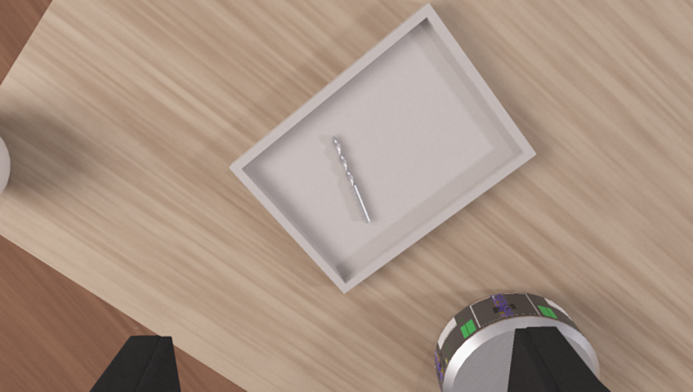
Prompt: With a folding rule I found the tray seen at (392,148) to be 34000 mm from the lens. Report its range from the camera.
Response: About 278 mm, going by the photo. Is 34000 mm a typo?

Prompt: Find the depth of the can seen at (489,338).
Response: 278 mm.

